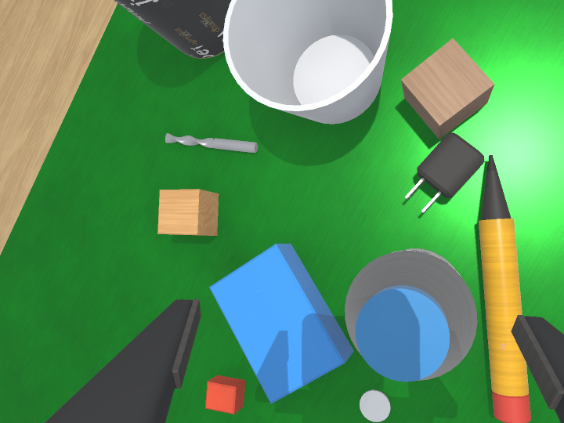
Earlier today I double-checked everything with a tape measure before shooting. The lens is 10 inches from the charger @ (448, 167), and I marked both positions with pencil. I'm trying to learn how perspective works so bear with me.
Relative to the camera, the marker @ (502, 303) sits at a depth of 9.7 inches.
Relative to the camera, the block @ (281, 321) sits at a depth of 10.5 inches.
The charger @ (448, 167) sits 10 inches from the camera.
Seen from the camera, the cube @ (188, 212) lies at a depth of 11.6 inches.
